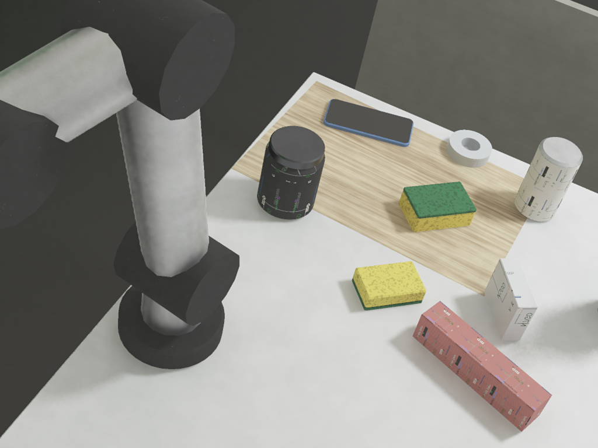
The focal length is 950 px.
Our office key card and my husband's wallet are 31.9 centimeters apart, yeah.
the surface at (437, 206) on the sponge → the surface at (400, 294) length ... 18.2 centimeters
